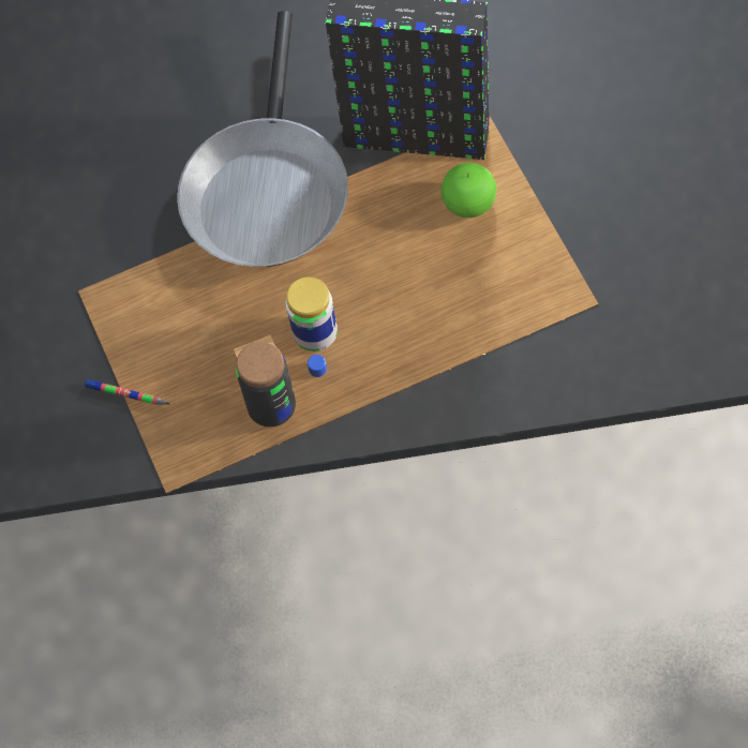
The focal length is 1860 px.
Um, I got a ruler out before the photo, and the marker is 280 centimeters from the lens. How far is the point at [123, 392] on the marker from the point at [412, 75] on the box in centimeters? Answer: 64 centimeters.
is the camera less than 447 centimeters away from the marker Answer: Yes.
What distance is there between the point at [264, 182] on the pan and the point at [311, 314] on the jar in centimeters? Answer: 33 centimeters.
